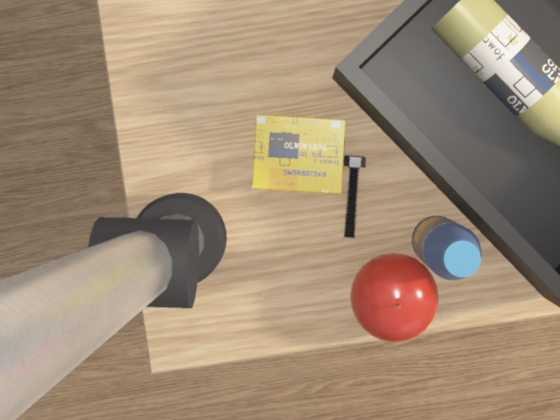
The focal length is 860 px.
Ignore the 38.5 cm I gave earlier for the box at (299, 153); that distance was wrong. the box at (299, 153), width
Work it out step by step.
Distance ≈ 81.4 cm
Opposite edges: (254, 151), (343, 156)
Size in pixels = √((343 - 254)² + (156 - 151)²) = 89 px
Actual size = distance · size in pixels / focal length = 81.4 · 89 / 860 = 8.4 cm
